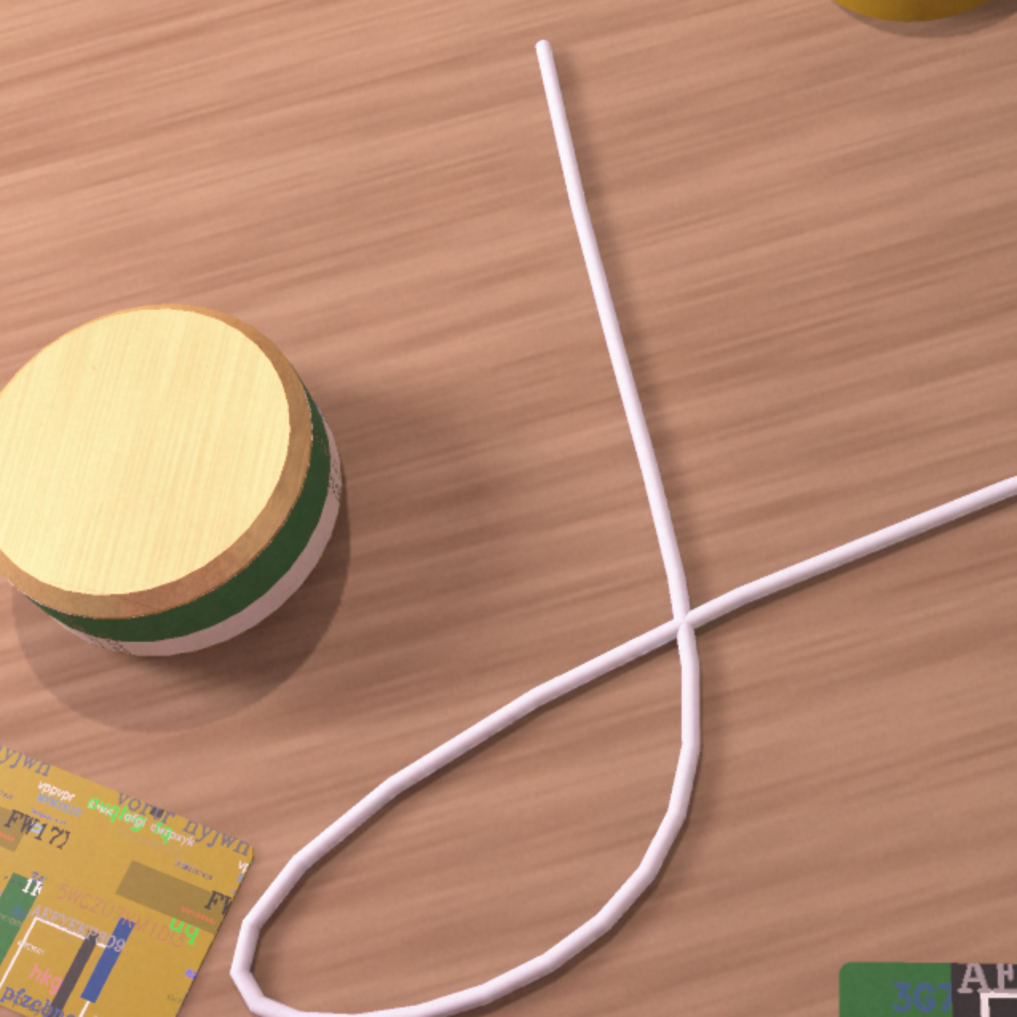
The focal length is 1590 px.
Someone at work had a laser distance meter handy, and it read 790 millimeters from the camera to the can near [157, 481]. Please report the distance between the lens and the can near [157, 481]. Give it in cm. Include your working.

Depth = 79.0 cm (as stated)
So the depth is 79.0 cm.
